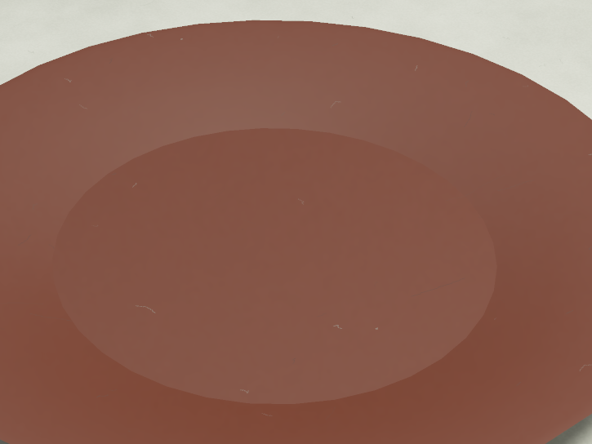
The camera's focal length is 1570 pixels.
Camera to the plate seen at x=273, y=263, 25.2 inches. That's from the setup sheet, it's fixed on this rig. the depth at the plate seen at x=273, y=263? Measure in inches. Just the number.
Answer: 25.2
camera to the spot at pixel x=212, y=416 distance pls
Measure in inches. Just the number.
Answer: 22.1
